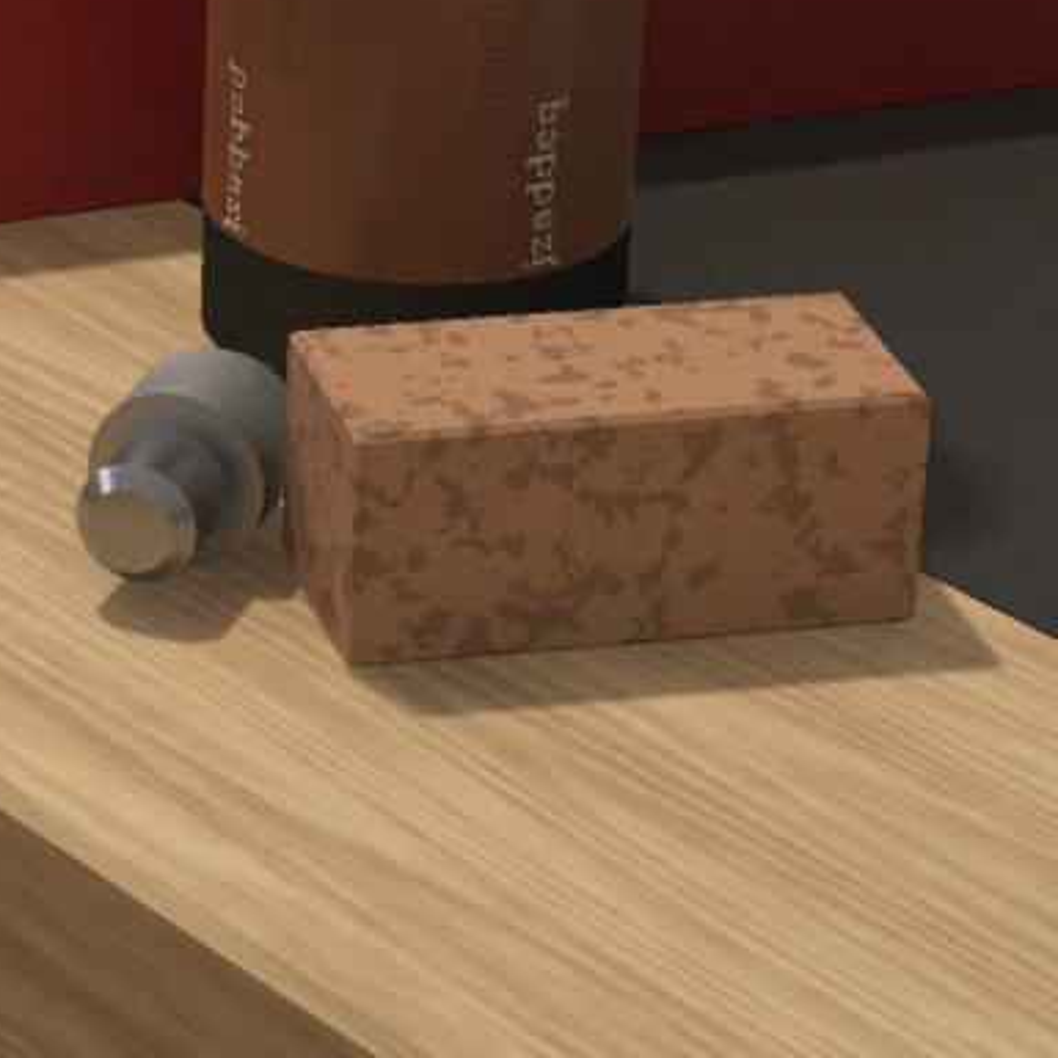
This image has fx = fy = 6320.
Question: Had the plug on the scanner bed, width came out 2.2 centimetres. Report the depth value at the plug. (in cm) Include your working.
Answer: True size ~ 2.2 cm (given)
Endpoints: (120, 405), (255, 531)
Size in the image = sqrt((255 - 120)**2 + (531 - 405)**2) = 185 px
Distance from the camera = focal length * true size / size in the image = 6320 * 2.2 / 185 = 75.2 cm
